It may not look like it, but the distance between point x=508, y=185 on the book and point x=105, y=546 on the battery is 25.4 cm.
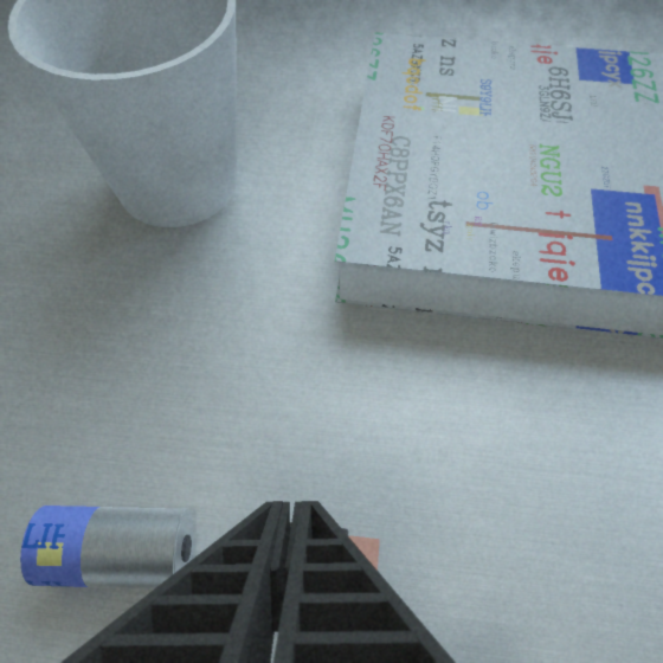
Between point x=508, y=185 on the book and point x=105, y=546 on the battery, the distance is 25.4 cm.
